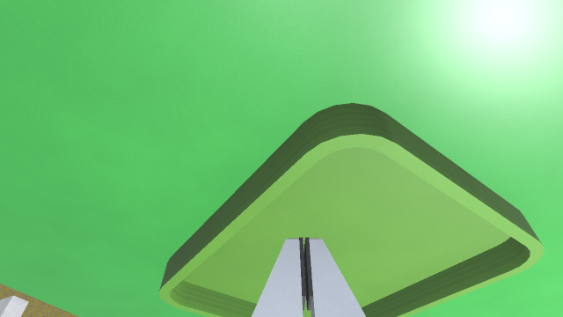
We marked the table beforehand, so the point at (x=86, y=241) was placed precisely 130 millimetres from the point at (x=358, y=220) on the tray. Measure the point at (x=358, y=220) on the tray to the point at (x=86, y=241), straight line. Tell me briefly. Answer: 130 millimetres, as you mentioned.
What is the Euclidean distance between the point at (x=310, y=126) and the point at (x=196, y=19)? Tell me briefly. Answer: 45 millimetres
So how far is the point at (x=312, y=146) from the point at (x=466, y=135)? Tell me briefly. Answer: Straight line: 57 millimetres.
